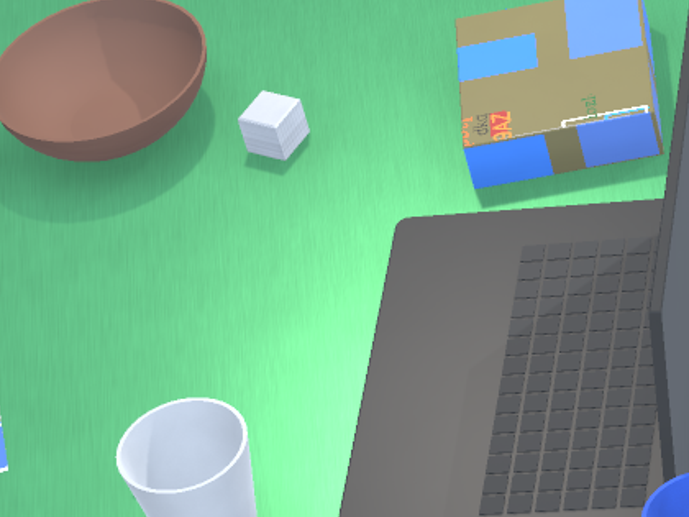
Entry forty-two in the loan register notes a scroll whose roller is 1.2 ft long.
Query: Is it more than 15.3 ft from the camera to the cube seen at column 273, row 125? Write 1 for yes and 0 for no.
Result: 0
